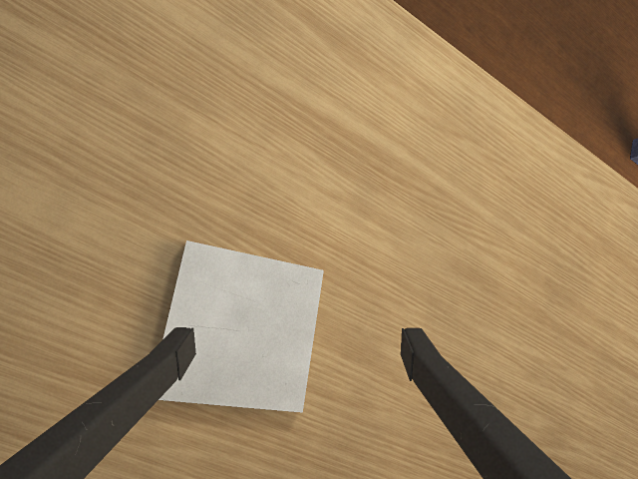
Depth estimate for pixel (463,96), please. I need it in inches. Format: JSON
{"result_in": 11.4}
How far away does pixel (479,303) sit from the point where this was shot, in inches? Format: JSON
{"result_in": 10.2}
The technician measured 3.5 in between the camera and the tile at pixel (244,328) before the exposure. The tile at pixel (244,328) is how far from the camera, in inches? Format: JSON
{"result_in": 3.5}
